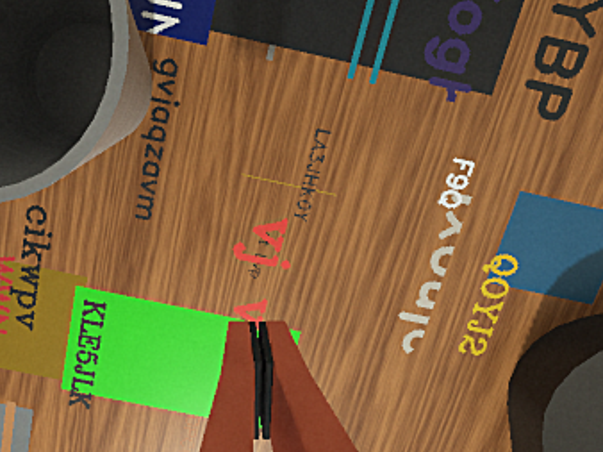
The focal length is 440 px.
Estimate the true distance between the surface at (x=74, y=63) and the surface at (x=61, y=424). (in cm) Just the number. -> 15.9
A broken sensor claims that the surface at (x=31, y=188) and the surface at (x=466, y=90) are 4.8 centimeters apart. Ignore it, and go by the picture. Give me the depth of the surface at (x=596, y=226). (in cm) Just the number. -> 20.7
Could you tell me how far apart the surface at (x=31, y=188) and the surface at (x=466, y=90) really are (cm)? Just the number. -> 16.2
